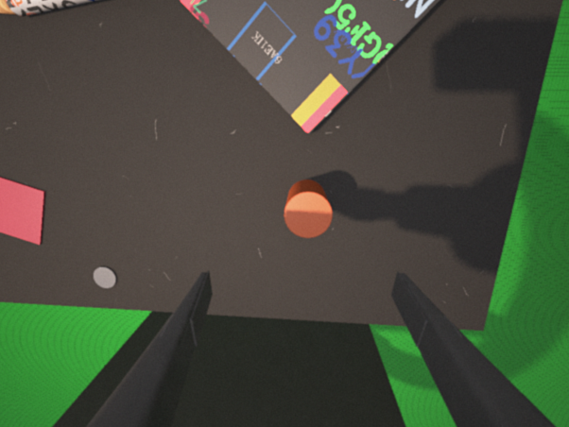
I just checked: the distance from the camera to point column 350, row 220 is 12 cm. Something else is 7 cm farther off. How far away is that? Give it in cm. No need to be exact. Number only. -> 19
